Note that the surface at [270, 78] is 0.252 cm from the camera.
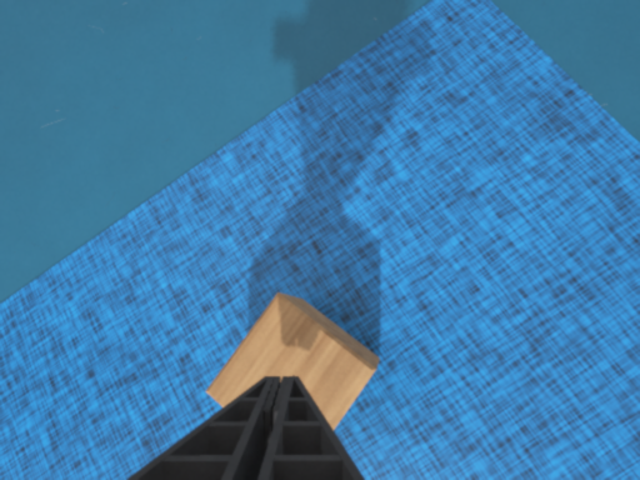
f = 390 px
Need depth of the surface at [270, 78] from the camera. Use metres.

Roughly 0.252 metres. The 0.252 cm figure must have the wrong number or unit.

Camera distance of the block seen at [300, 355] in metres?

0.159 metres

